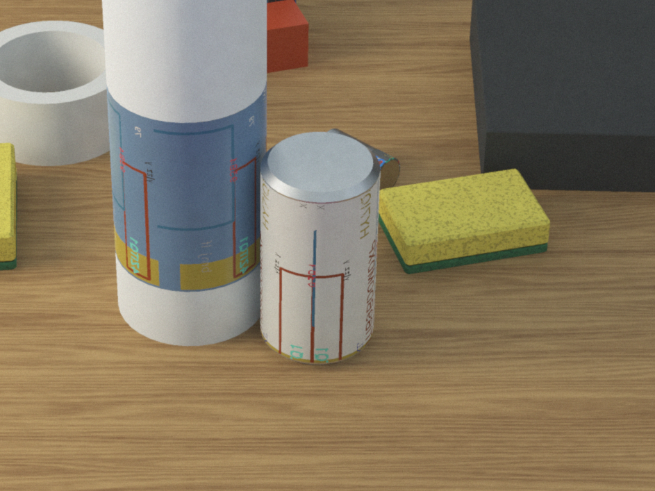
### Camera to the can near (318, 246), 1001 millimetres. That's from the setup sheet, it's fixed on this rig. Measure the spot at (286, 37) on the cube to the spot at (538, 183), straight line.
192 millimetres.

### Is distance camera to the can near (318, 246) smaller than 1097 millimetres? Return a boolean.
True

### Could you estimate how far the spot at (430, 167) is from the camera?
1194 millimetres.

